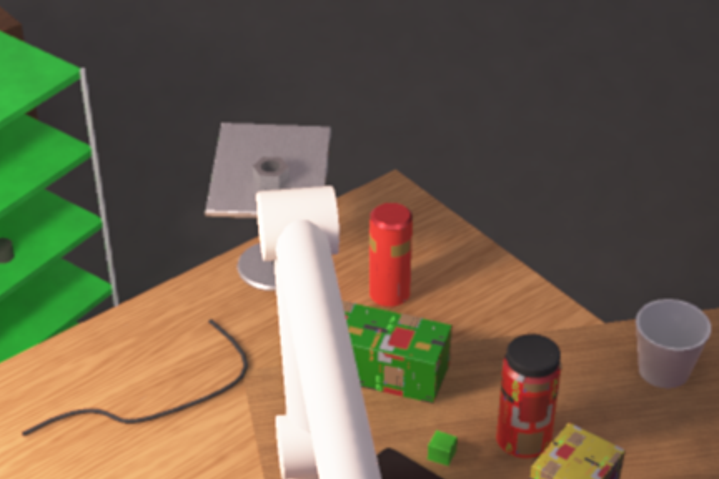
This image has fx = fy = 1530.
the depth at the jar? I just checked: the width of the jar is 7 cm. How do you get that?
Physical size = 7.0 cm, as given
Edges: (500, 393), (556, 398)
Apparent size = sqrt((556 - 500)**2 + (398 - 393)**2) = 56 px
Depth = focal length * physical size / apparent size = 1530 * 7.0 / 56 = 191.2 cm
